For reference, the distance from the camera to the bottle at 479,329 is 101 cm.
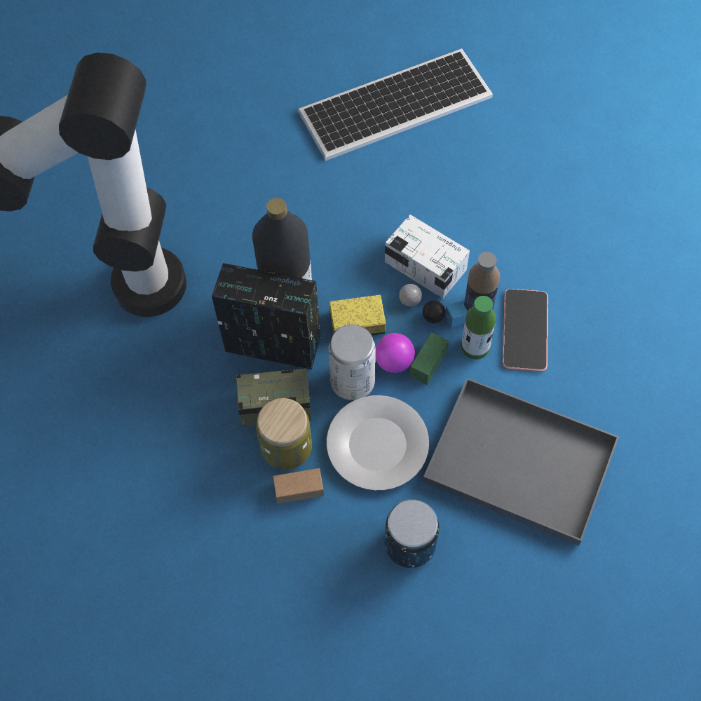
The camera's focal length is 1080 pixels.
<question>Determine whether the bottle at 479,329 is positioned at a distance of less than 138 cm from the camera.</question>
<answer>yes</answer>
